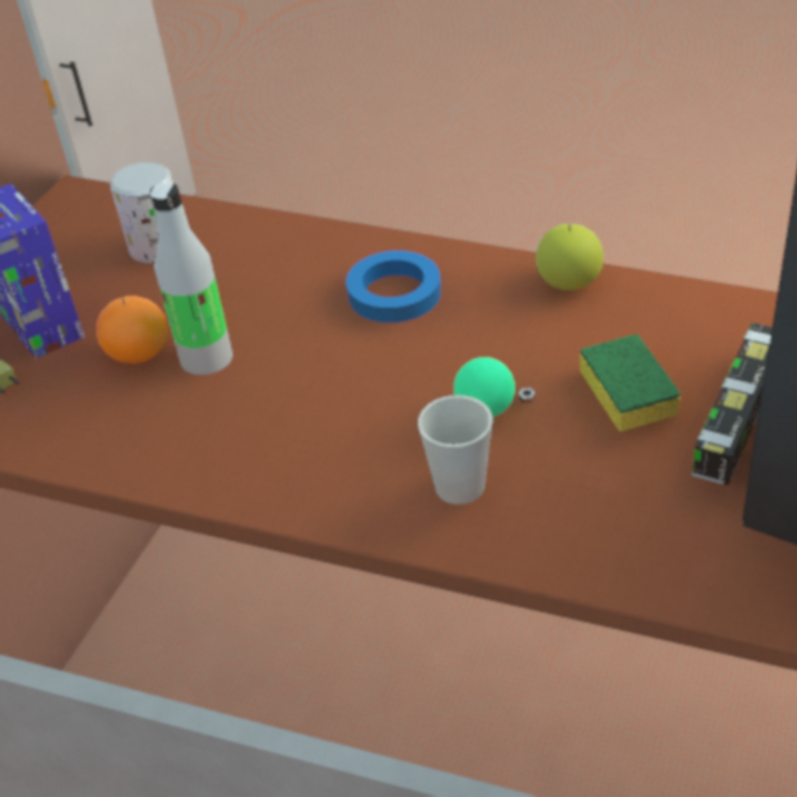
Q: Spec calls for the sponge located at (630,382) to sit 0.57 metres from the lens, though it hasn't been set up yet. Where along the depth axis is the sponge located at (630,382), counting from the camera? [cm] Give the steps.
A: True span ≈ 8.0 cm
Edges: (599, 401), (658, 362)
Apparent span = √((658 - 599)² + (401 - 362)²) = 71 px
Focal length ≈ 1230 px
Depth = focal length × true span / apparent span = 1230 × 8.0 / 71 = 138.6 cm
